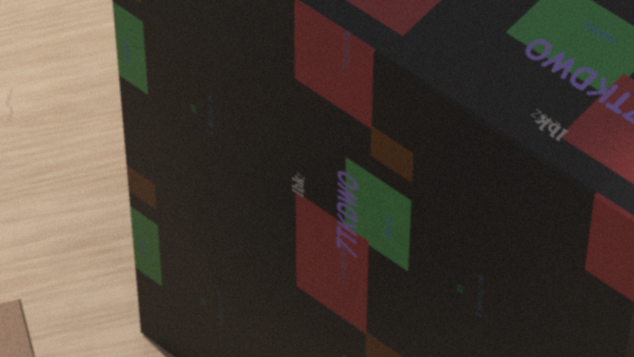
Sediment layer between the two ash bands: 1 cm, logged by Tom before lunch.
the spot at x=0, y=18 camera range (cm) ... 97
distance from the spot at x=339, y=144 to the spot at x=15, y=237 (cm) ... 21
